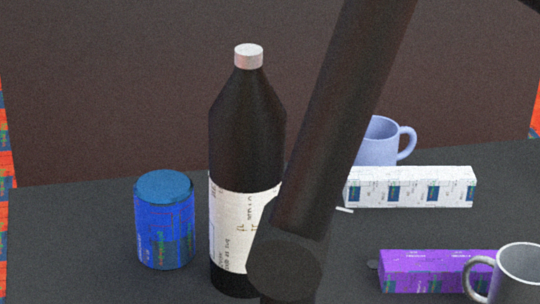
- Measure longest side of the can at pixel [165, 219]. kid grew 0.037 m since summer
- 0.125 m
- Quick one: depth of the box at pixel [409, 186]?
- 1.252 m
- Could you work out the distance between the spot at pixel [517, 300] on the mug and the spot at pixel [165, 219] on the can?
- 0.418 m
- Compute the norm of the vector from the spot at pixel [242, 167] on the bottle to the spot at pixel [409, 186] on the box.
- 0.341 m
